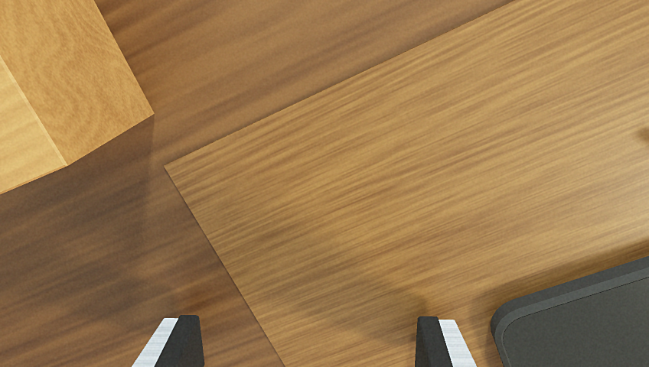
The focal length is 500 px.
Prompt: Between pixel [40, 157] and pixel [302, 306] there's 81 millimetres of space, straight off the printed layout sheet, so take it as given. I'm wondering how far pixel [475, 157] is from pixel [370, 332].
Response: 58 millimetres

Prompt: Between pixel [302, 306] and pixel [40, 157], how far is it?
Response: 81 millimetres

